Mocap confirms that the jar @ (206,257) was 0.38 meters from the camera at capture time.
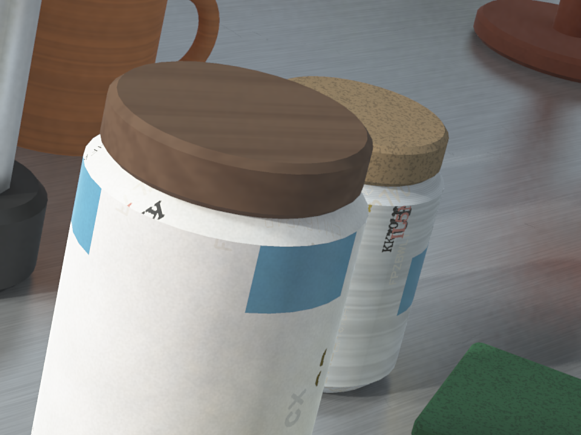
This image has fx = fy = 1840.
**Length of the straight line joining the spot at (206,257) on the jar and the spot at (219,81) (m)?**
Straight line: 0.052 meters.

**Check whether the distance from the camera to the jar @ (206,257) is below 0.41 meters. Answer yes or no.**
Yes.

